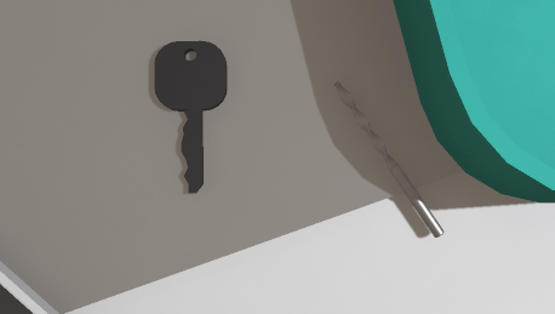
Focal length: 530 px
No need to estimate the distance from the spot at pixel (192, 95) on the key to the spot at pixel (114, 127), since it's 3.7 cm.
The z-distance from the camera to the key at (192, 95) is 24.1 cm.
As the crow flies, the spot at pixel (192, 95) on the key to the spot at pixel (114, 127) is 3.7 cm.
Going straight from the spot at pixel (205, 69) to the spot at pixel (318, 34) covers 5.3 cm.
